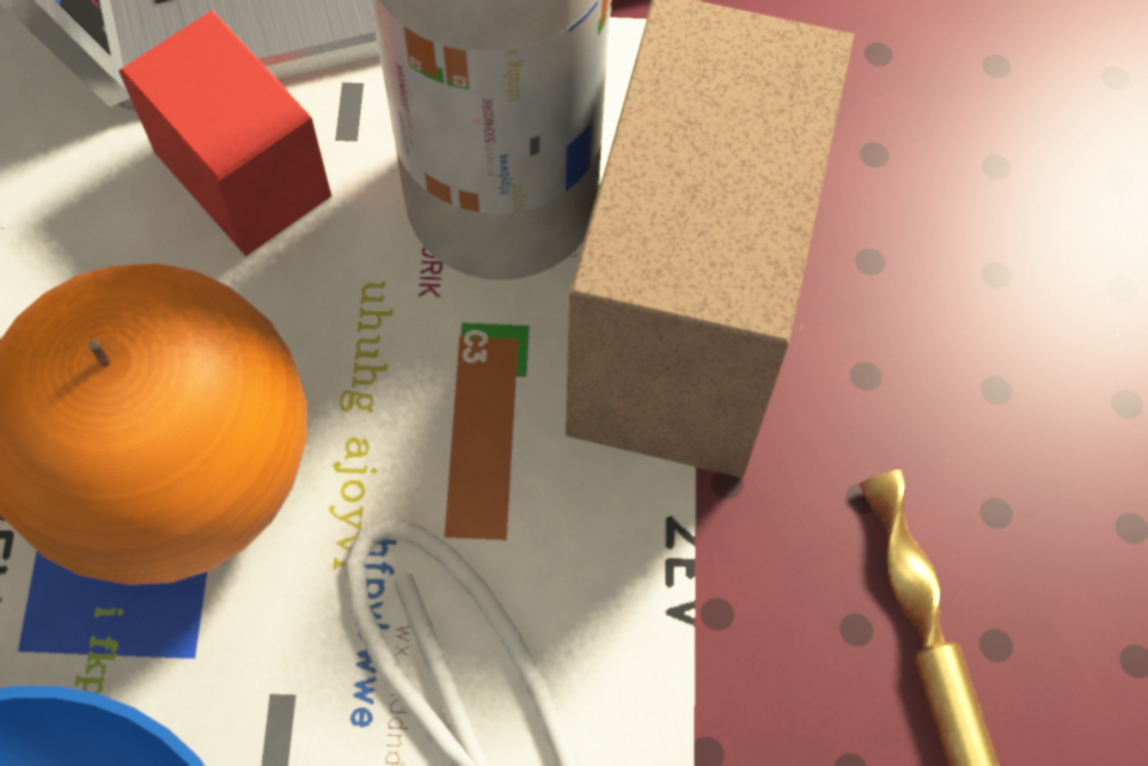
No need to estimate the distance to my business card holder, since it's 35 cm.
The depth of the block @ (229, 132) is 43 cm.
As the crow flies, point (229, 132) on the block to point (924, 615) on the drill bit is 23 cm.
